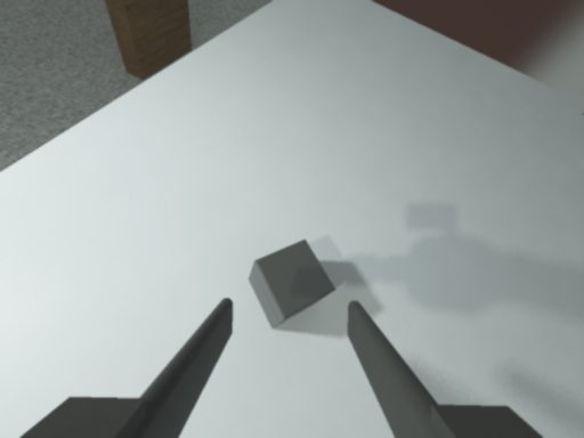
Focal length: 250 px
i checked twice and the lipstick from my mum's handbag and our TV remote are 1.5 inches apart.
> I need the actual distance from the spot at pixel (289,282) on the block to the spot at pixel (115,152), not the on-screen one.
10.8 inches
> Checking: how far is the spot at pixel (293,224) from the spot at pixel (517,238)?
15.6 inches
